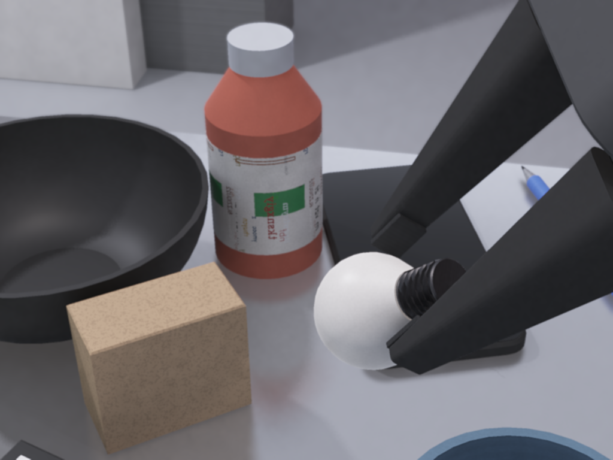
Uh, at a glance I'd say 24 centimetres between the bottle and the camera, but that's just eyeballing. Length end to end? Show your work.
Depth ≈ 49.4 cm
Edges: (261, 22), (265, 278)
Size in pixels = √((265 − 261)² + (278 − 22)²) = 256 px
Focal length ≈ 1030 px
Actual size = depth × size in pixels / focal length = 49.4 × 256 / 1030 = 12.3 cm
